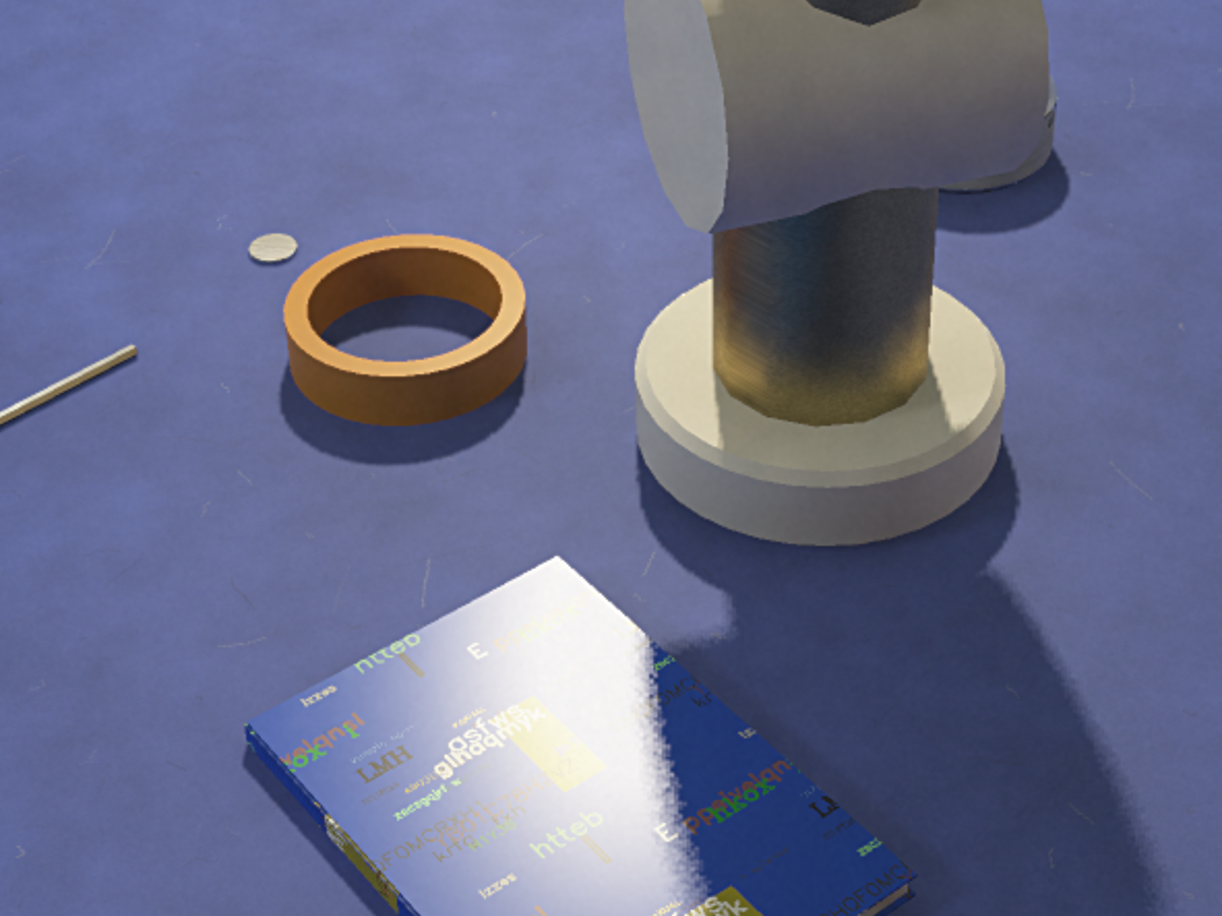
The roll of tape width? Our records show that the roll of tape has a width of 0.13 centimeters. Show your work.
0.13 centimeters can't be right, so I'll go by the picture.
Depth ≈ 92.8 cm
Endpoints: (288, 342), (525, 318)
Size in the image = √((525 - 288)² + (342 - 318)²) = 238 px
Focal length ≈ 2420 px
True size = depth × size in the image / focal length = 92.8 × 238 / 2420 = 9.1 cm
